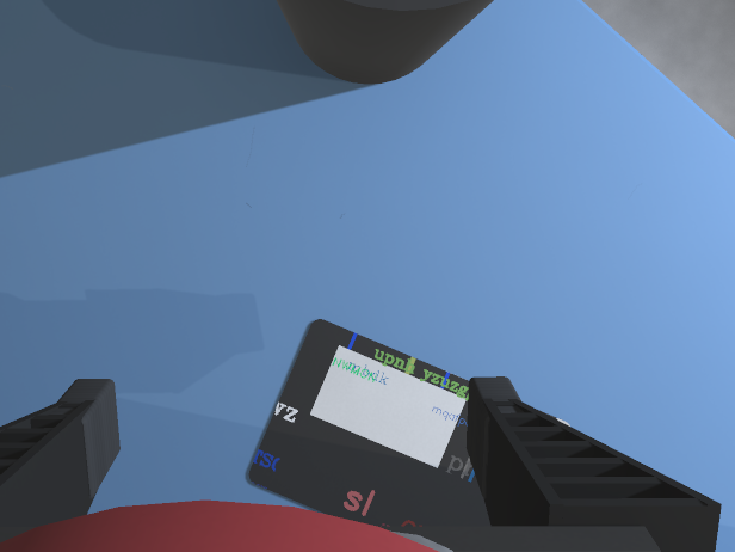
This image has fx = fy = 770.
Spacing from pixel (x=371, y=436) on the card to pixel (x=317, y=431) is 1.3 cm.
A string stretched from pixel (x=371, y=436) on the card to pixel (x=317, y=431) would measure 1.3 cm.
